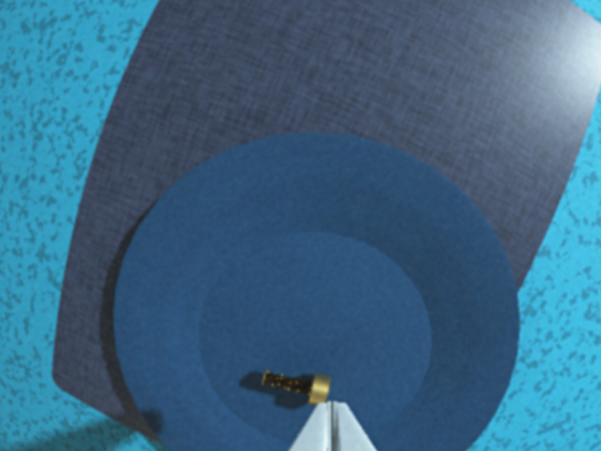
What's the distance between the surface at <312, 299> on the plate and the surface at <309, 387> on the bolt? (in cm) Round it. 5 centimeters.
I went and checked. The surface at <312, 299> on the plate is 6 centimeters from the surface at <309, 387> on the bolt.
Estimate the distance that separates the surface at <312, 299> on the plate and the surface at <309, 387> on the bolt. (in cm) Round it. 6 centimeters.
